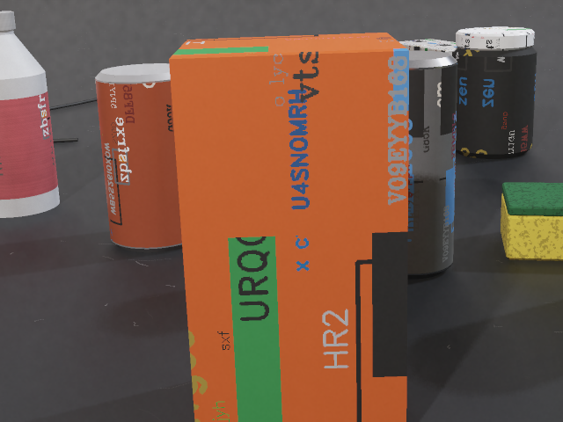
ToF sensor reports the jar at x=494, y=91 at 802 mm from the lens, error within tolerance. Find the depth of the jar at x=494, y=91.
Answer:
802 mm.
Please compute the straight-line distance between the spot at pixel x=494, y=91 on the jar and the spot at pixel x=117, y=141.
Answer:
380 mm.
